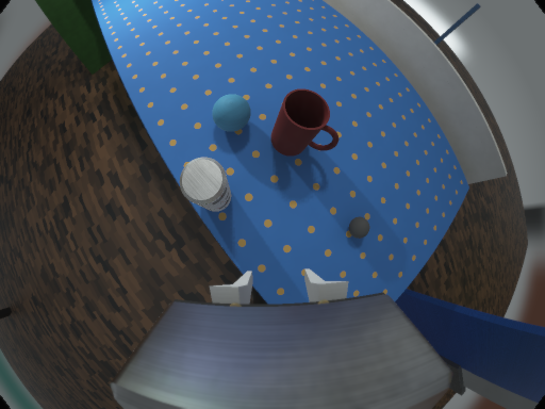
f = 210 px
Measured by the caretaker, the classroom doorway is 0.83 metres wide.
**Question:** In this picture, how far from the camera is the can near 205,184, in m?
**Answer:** about 0.211 metres

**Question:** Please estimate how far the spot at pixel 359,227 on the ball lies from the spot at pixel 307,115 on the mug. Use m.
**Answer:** about 0.213 metres

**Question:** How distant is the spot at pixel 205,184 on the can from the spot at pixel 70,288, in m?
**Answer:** about 1.688 metres

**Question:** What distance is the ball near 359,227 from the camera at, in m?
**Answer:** about 0.339 metres

